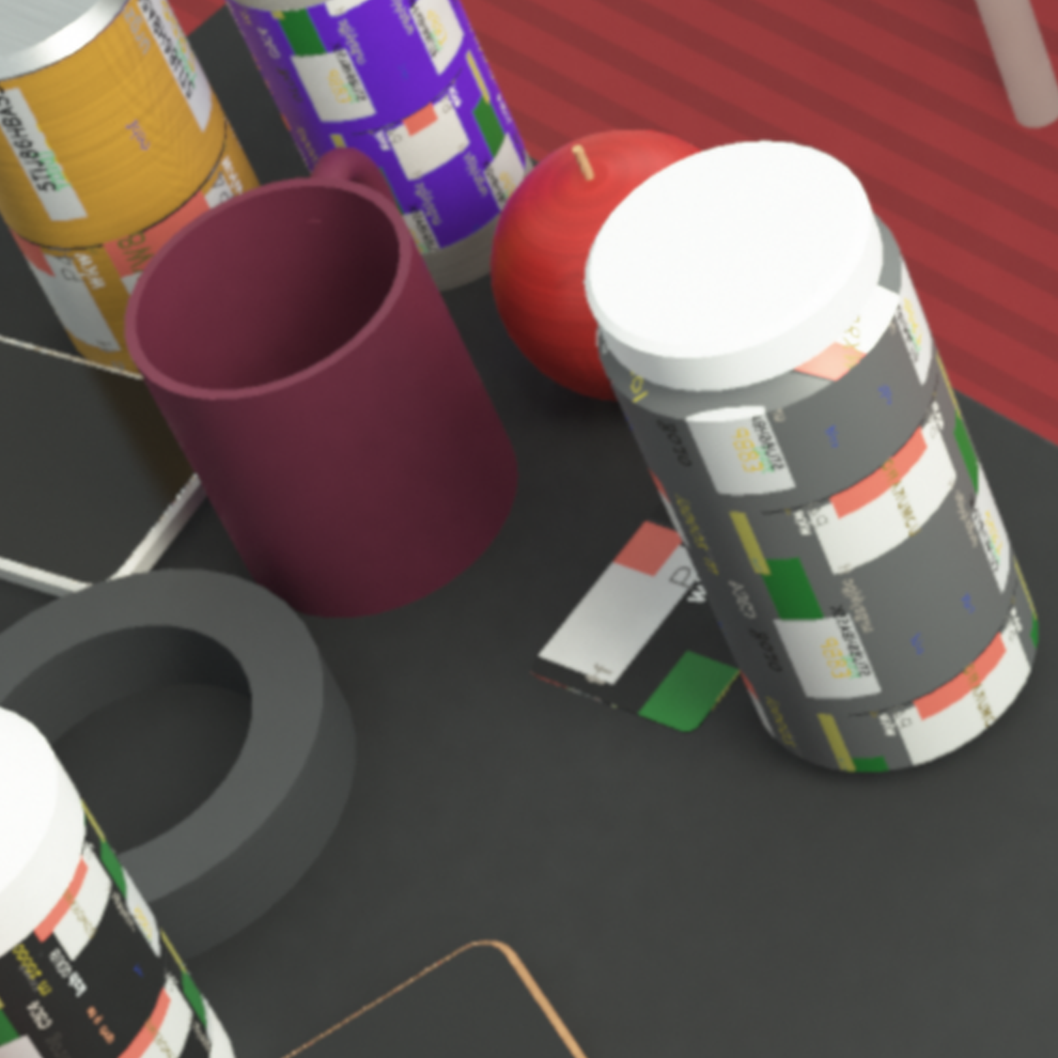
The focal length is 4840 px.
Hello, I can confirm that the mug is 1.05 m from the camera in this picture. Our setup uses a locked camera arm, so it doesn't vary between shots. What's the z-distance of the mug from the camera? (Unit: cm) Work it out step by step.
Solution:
Depth = 105.0 cm (as stated)
No estimate is needed, so the answer is 105.0 cm.
